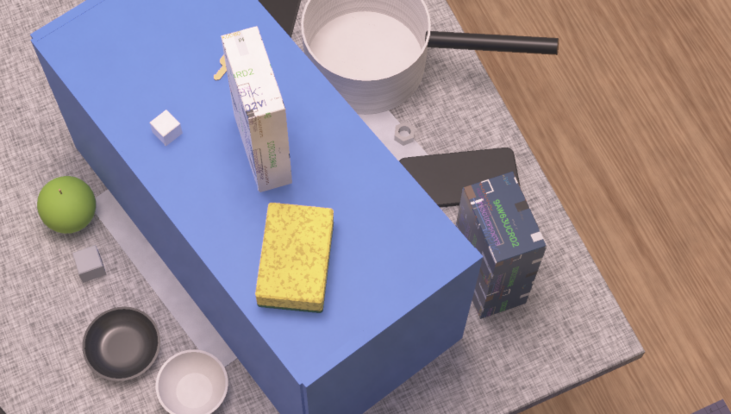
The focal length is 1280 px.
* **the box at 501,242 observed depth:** 1.45 meters
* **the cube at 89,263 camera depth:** 1.61 meters
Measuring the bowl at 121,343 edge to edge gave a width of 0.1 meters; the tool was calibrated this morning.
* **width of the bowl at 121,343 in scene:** 0.1 meters
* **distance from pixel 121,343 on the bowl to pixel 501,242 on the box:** 0.53 meters
